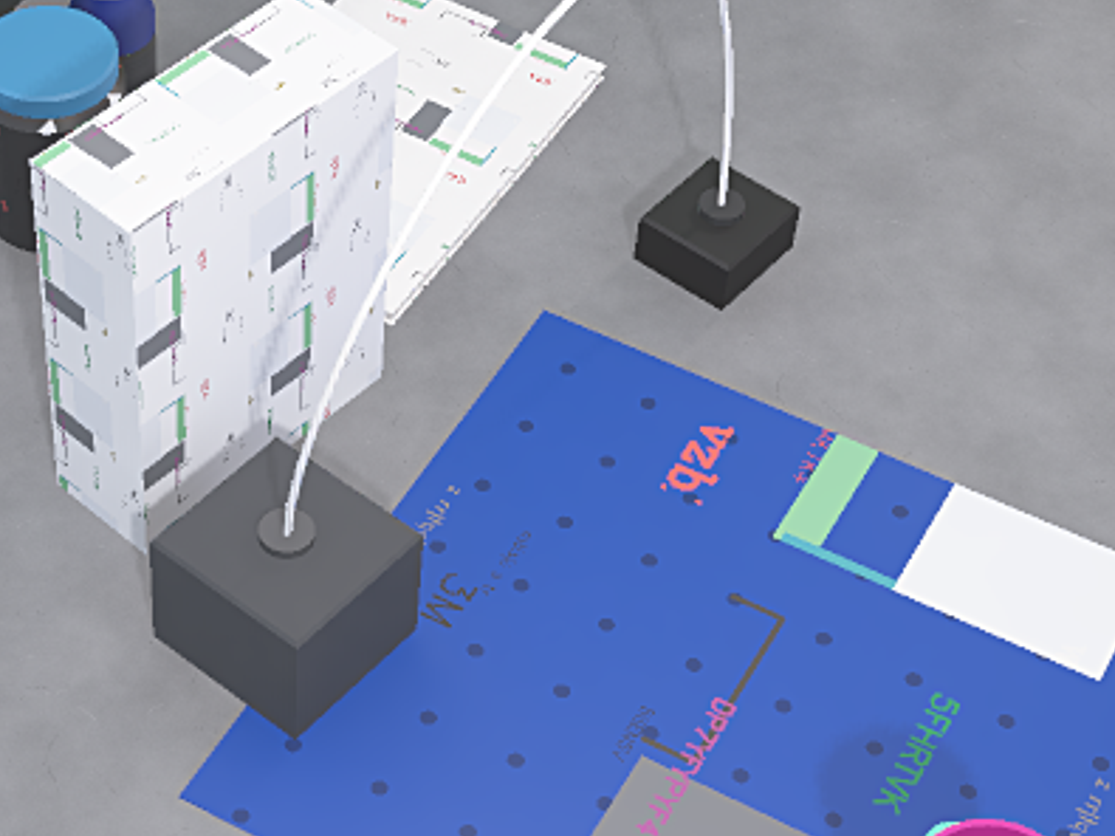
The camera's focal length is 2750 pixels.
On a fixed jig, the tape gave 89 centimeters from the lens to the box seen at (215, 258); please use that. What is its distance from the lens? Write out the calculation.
Distance = 89.0 cm (given)
Answer: 89.0 cm
